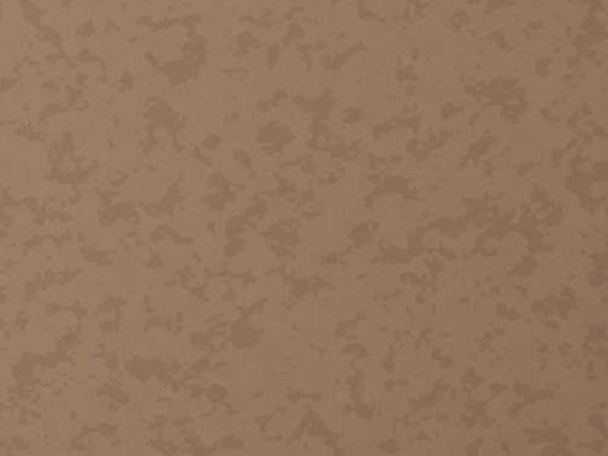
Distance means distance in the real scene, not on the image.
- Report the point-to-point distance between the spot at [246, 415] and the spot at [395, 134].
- A straight line from the spot at [246, 415] to the spot at [395, 134] would be 63 mm long.
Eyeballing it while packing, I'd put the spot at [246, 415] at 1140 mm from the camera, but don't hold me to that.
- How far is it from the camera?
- Measured from the camera, the spot at [246, 415] is 543 mm away.
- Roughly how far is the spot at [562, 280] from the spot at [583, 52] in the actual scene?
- The vector from the spot at [562, 280] to the spot at [583, 52] has a length of 46 mm.
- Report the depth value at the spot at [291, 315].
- In camera coordinates, the spot at [291, 315] has a depth of 535 mm.
